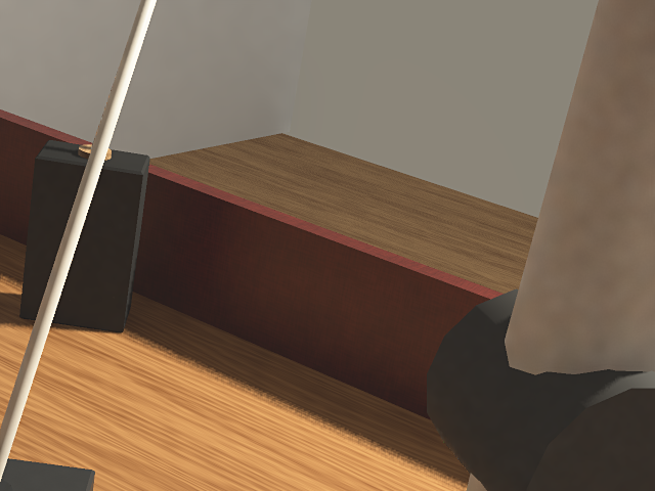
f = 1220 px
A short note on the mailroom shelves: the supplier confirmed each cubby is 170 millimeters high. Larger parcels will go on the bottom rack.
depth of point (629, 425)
The range from the camera to point (629, 425) is 534 millimeters.
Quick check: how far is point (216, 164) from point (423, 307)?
Measured in 3D, the distance from point (216, 164) to point (423, 307) is 3925 millimeters.
